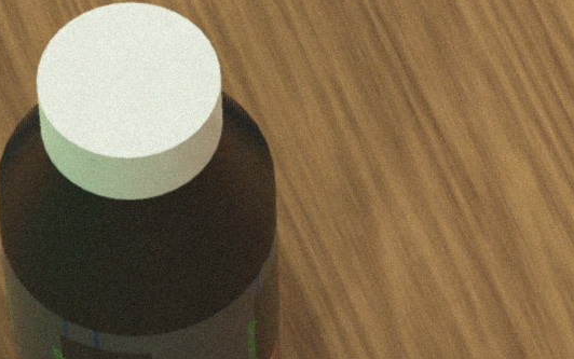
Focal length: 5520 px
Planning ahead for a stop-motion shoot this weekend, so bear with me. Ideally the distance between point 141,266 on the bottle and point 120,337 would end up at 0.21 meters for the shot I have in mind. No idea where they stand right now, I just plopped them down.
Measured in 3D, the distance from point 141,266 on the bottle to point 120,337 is 0.019 meters.
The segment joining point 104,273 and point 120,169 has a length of 0.025 meters.
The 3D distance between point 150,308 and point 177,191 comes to 0.023 meters.
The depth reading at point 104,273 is 0.911 meters.
